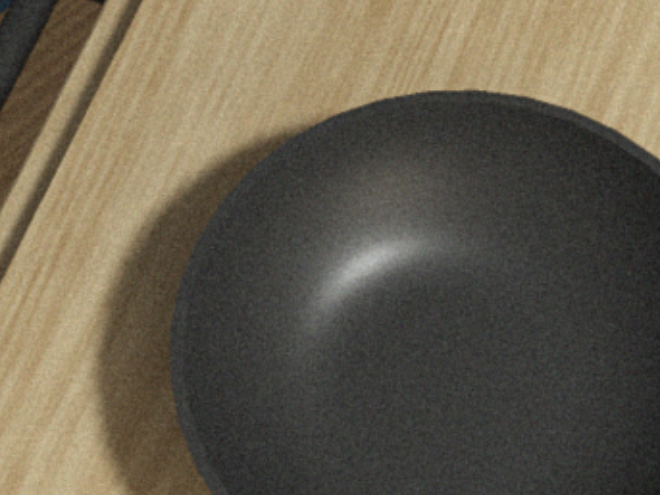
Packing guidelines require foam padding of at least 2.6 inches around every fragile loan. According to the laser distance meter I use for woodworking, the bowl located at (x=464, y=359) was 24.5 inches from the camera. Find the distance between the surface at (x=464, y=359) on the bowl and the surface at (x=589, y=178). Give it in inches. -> 2
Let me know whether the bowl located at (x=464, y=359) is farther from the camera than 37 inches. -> no
